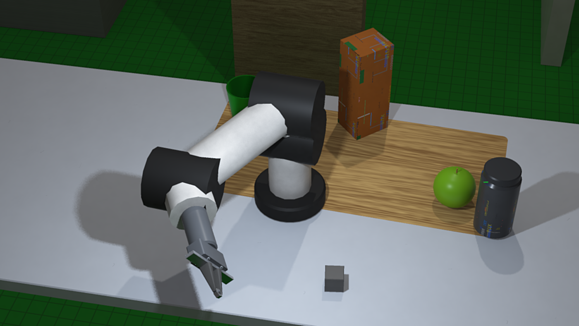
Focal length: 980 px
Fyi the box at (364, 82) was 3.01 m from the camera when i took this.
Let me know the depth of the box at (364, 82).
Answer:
No need to estimate: it's 3.01 m.
